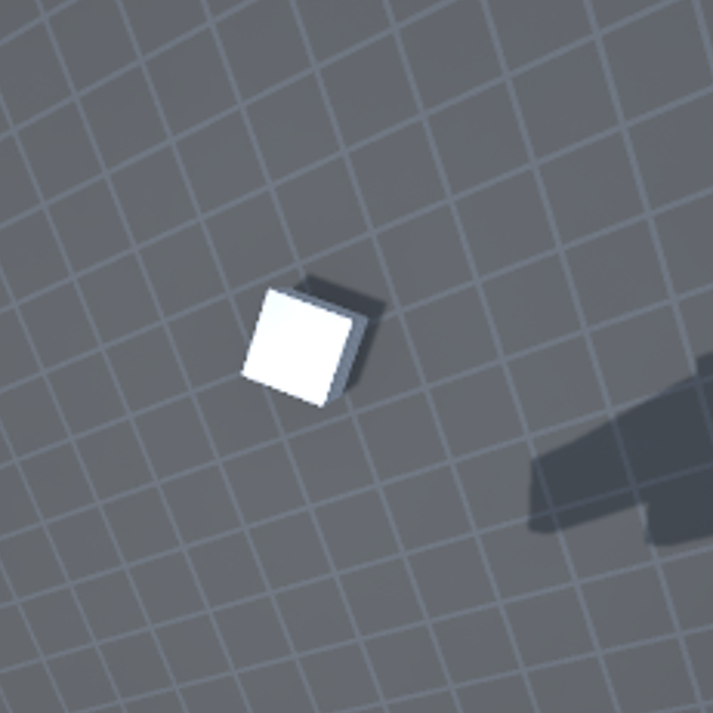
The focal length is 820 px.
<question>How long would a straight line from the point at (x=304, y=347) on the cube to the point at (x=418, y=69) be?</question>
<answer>~3.2 in</answer>
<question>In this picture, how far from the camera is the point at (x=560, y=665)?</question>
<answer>~9.7 in</answer>
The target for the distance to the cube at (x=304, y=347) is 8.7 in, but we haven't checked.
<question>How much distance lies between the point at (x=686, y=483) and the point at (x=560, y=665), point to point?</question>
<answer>~2.6 in</answer>
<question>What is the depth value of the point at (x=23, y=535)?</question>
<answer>~11 in</answer>
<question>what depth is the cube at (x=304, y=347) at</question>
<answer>~9 in</answer>
